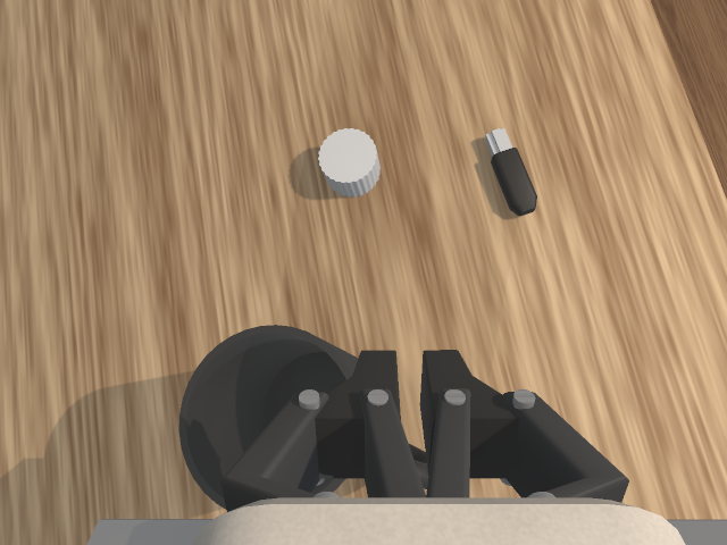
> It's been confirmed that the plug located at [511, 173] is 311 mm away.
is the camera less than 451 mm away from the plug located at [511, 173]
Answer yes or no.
yes
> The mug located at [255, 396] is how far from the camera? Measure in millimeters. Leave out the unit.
289
